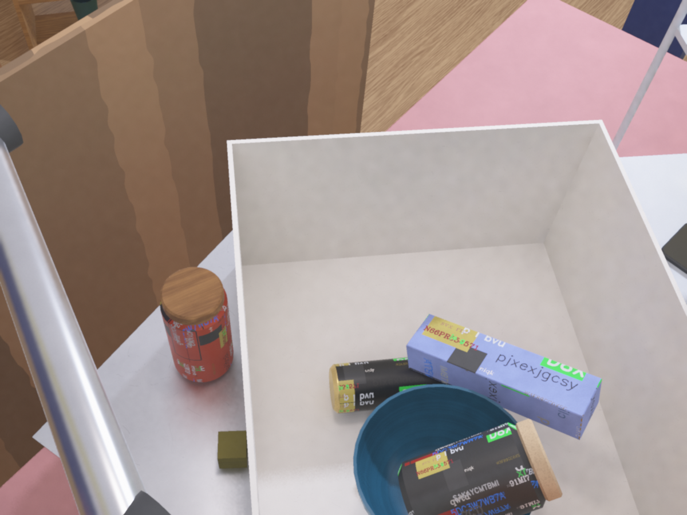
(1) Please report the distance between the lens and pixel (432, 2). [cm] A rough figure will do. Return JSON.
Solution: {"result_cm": 254}
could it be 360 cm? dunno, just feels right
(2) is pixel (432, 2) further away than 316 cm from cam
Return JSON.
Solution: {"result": false}
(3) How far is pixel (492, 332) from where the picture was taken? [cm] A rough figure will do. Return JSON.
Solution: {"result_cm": 91}
